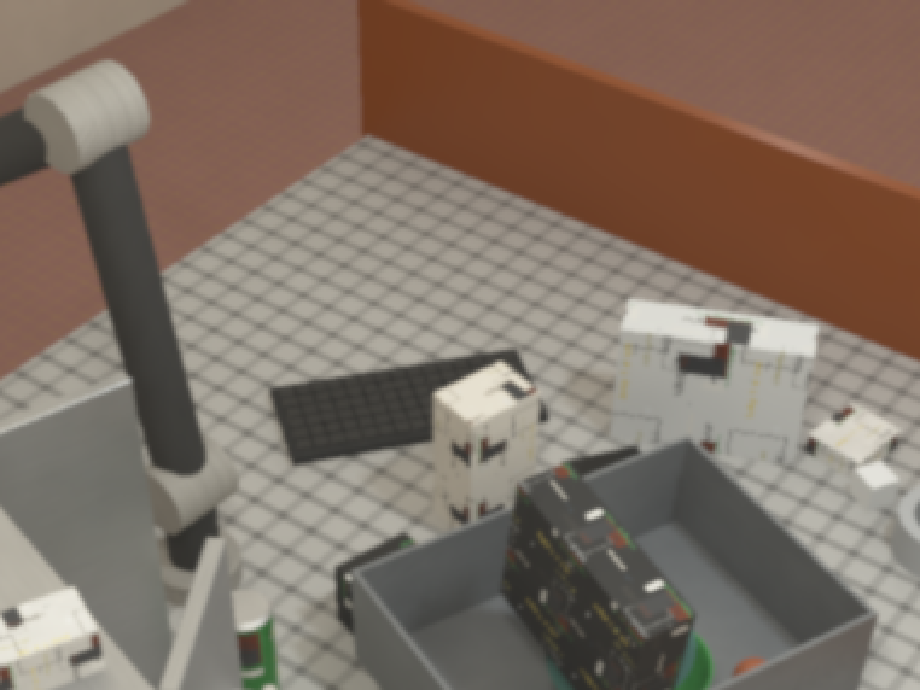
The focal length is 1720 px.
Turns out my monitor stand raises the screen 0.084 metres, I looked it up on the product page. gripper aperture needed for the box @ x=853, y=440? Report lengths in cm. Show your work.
Distance from the camera ≈ 194.2 cm
Edge pixels: (824, 424), (882, 458)
Apparent size = √((882 - 824)² + (458 - 424)²) = 67 px
Real size = distance from the camera · apparent size / focal length = 194.2 · 67 / 1720 = 7.6 cm
